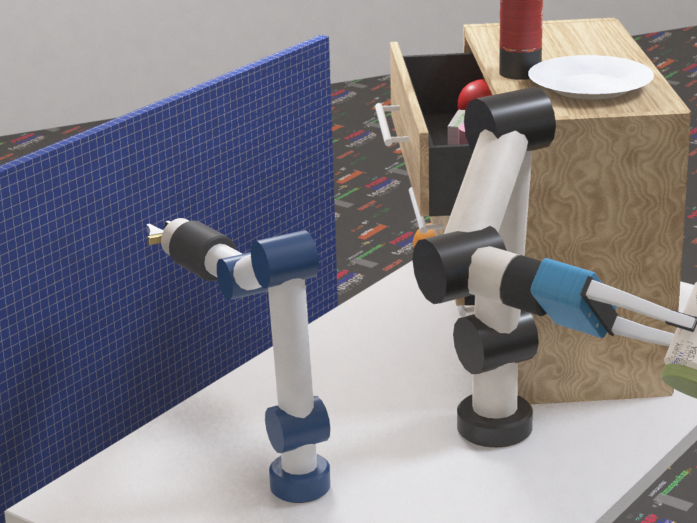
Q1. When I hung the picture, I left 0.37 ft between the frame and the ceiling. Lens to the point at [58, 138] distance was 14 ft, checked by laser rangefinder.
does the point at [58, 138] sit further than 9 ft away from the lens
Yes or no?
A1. Yes

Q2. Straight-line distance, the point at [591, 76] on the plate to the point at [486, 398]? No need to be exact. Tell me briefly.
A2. 1 ft

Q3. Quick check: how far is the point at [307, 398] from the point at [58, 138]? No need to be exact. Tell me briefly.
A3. It comes to 9 ft.

